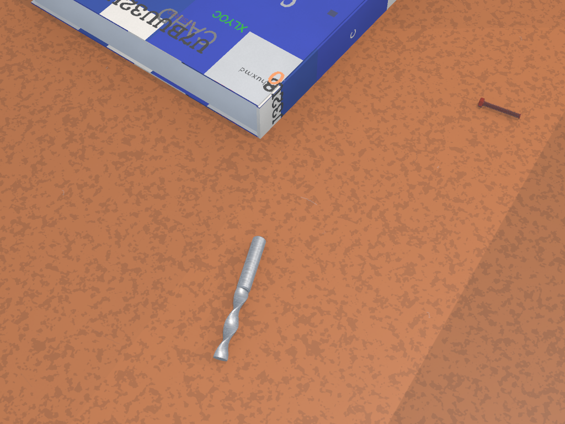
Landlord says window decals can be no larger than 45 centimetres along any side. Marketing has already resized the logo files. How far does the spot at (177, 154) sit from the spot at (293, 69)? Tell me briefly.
approx 7.4 centimetres
